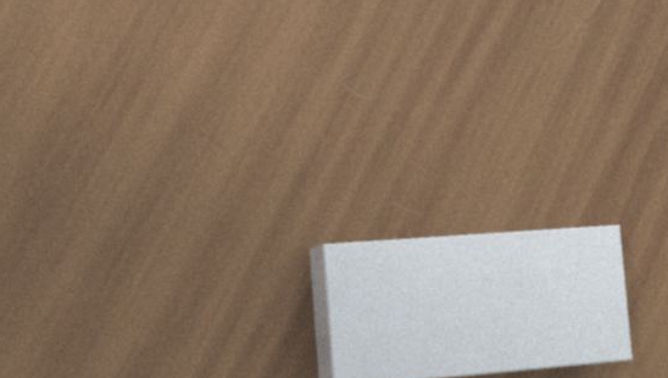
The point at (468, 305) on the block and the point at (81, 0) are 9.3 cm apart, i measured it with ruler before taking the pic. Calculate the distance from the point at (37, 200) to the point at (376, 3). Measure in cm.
It comes to 7.7 cm.
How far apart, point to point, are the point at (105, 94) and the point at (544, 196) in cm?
Straight line: 9 cm.
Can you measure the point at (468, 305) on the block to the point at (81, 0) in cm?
Straight line: 9.3 cm.
